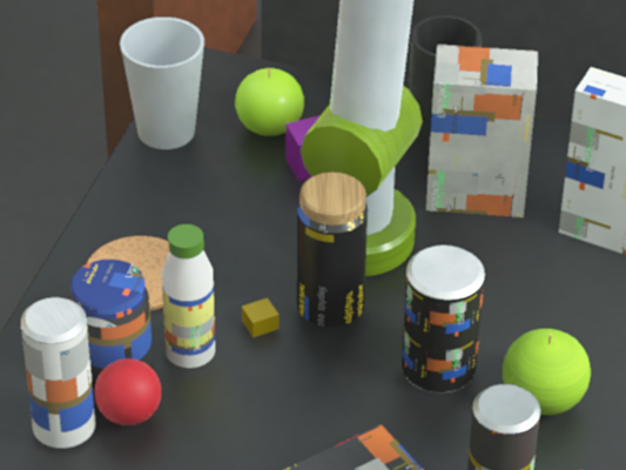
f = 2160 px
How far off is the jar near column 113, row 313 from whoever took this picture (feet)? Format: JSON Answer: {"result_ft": 6}
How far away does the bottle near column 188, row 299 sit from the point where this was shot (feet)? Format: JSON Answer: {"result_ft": 6.1}
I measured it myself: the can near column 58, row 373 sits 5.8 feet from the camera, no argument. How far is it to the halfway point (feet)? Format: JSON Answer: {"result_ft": 2.9}
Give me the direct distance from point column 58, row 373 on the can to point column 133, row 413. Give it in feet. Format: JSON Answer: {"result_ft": 0.3}
